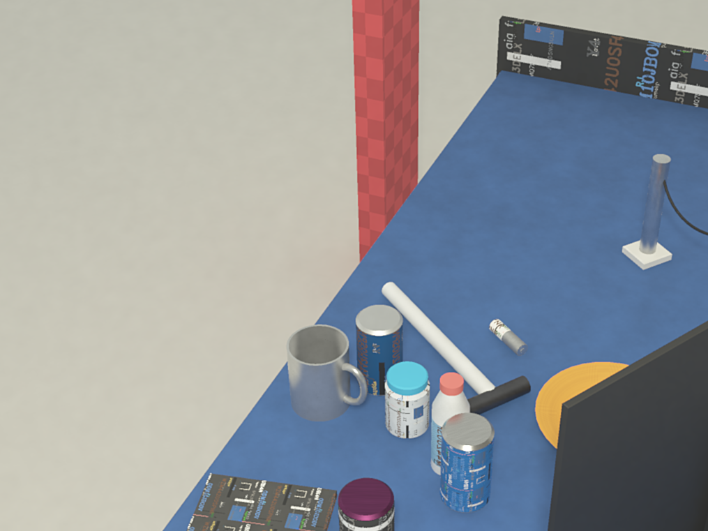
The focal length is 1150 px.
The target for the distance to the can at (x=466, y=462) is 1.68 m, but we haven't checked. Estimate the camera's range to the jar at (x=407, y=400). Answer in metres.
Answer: 1.54
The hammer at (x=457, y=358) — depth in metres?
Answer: 1.68
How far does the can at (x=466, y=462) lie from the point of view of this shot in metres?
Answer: 1.42
